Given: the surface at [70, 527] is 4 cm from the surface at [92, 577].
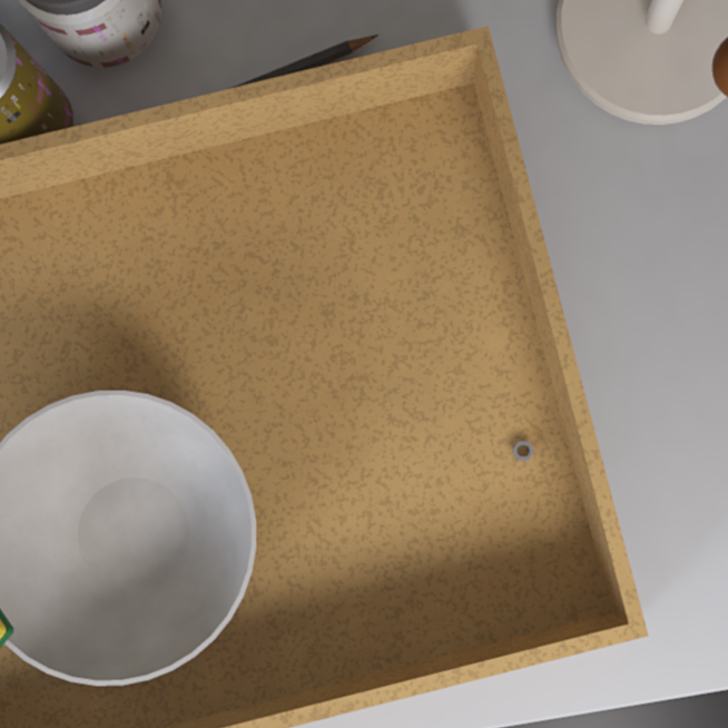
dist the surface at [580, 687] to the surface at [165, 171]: 49 cm
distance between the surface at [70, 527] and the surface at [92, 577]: 4 cm
